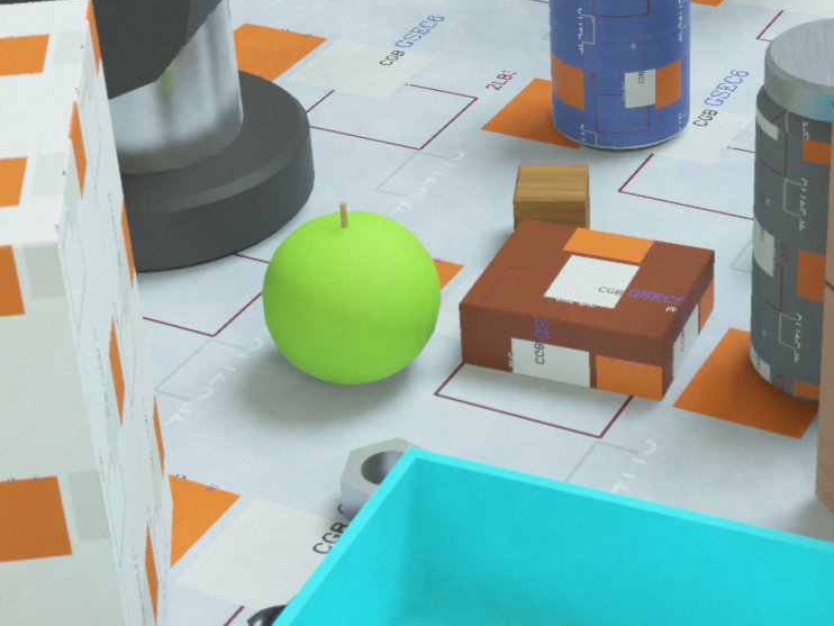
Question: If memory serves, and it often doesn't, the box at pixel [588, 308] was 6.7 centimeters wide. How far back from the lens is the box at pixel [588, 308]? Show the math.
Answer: Real span ≈ 9.3 cm
Opposite edges: (474, 285), (701, 328)
Apparent span = √((701 − 474)² + (328 − 285)²) = 231 px
Focal length ≈ 2040 px
Depth = focal length × real span / apparent span = 2040 × 9.3 / 231 = 82.1 cm
